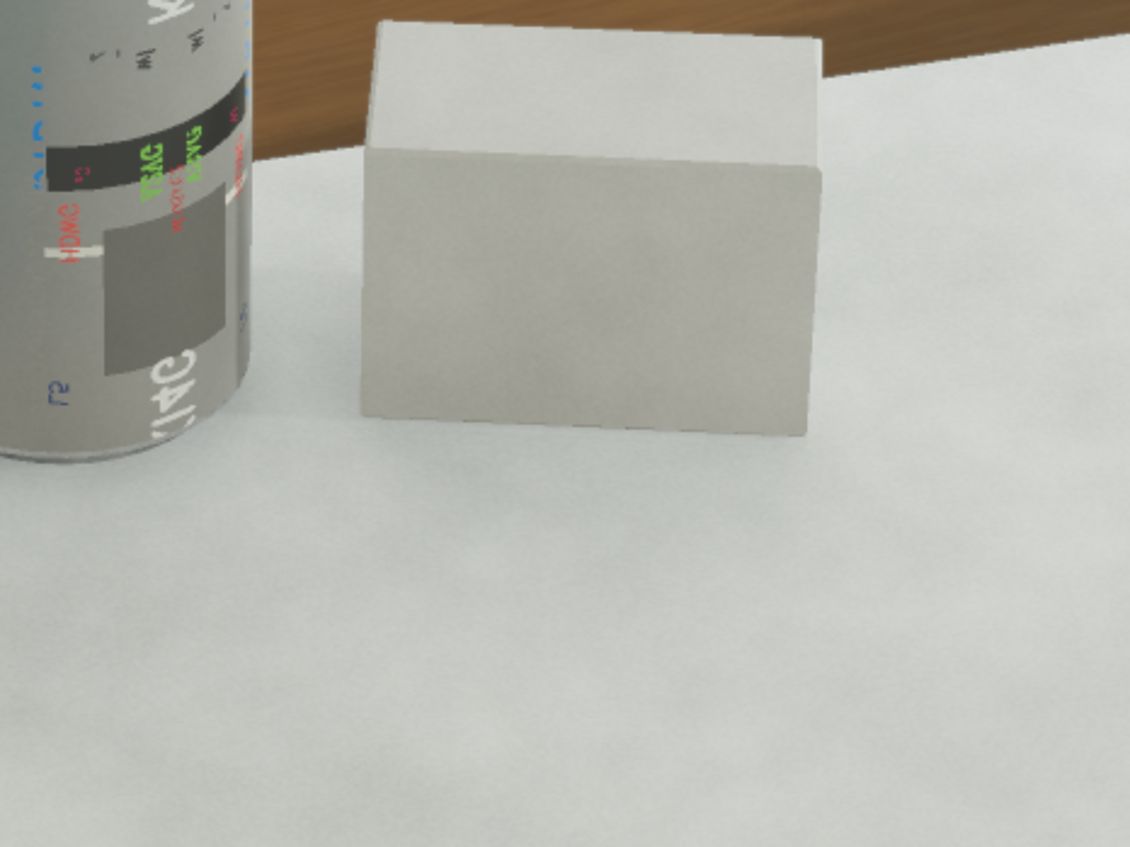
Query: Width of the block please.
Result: 0.06m
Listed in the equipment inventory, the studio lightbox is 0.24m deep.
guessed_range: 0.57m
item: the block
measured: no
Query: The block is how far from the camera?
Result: 0.86m
